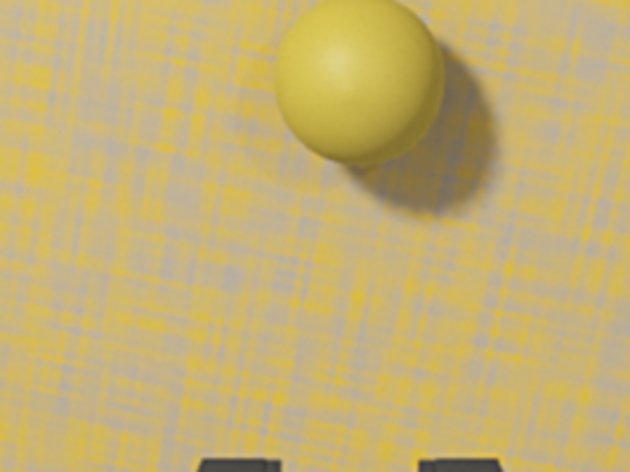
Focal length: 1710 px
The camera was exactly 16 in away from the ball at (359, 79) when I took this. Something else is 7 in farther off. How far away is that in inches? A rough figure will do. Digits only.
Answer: 23
